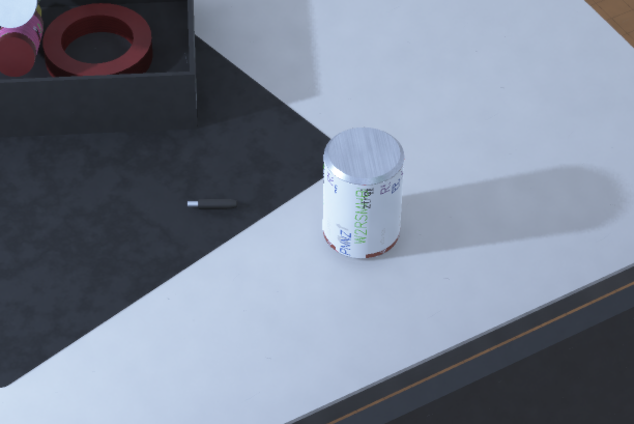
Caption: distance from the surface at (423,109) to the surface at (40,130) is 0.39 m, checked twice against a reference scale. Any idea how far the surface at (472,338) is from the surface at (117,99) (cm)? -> Approximately 43 centimetres.
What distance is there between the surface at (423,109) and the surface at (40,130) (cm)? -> 39 centimetres.
